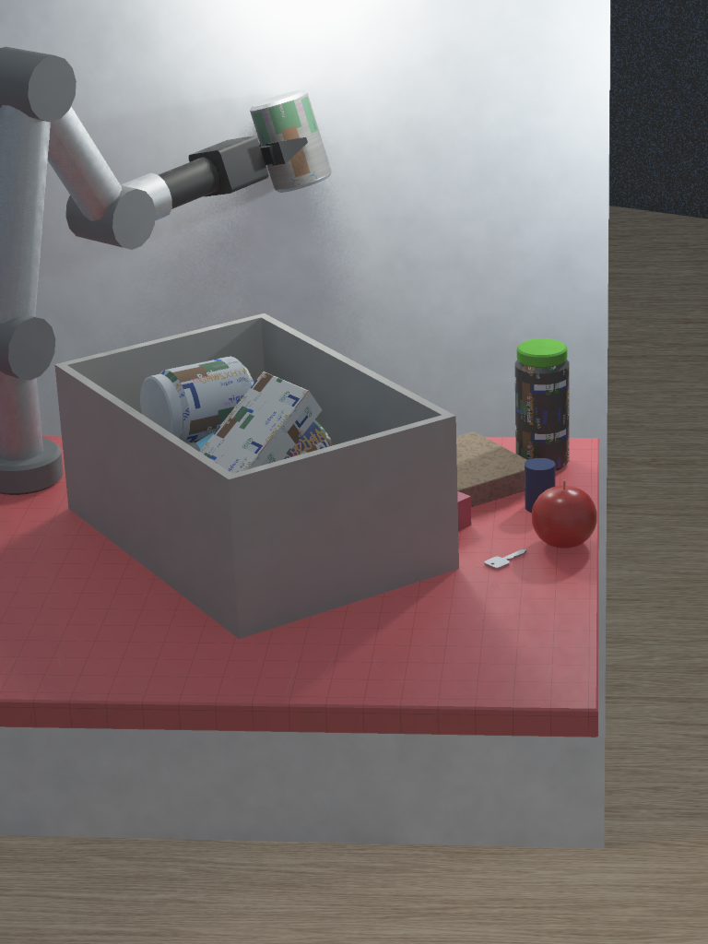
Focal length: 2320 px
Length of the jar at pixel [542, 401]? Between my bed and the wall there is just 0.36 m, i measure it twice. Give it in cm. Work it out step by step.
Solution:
Depth ≈ 257.8 cm
Edges: (542, 338), (542, 457)
Apparent span = 457 − 338 = 119 px
Real span = depth × apparent span / focal length = 257.8 × 119 / 2320 = 13.2 cm
